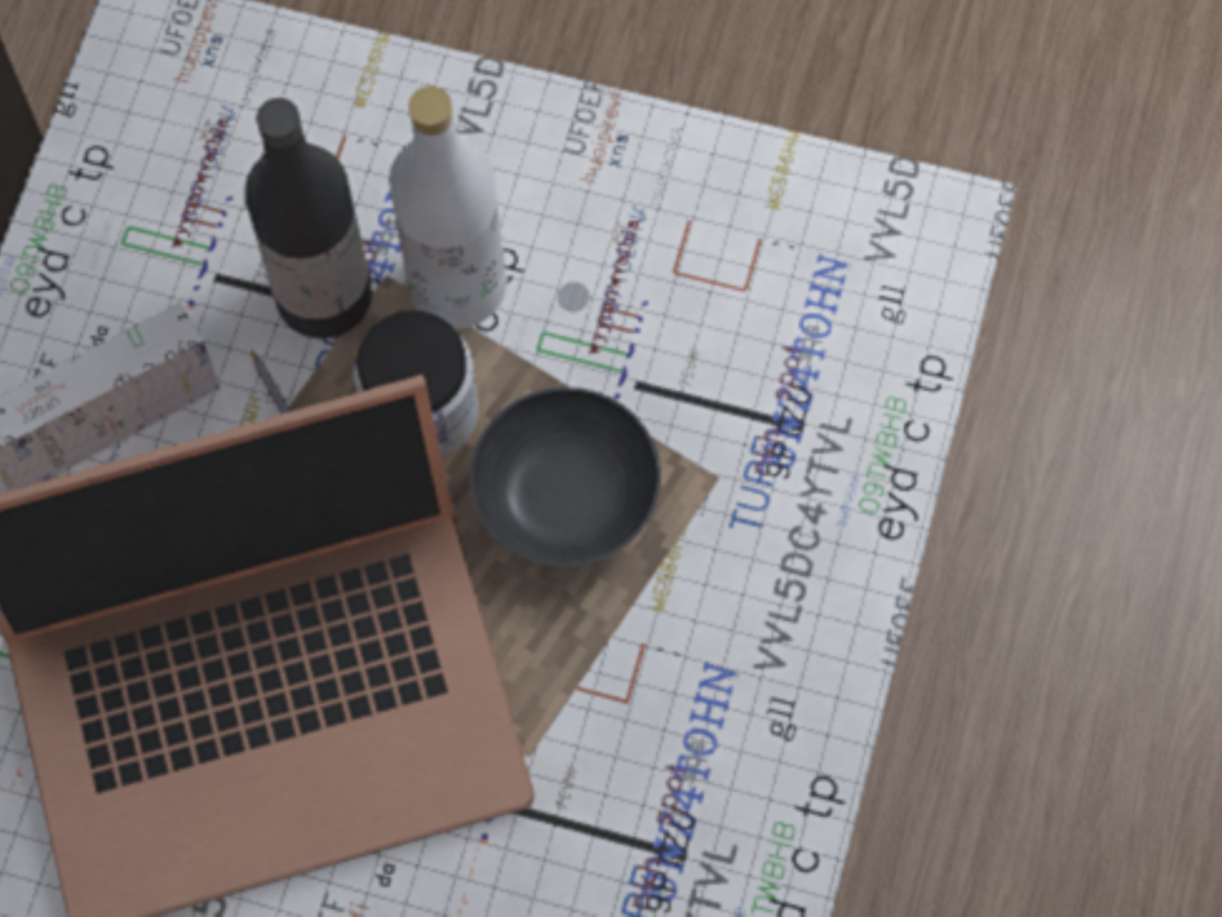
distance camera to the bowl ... 2.22 m
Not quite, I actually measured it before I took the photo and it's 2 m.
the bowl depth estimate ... 2 m
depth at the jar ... 1.94 m
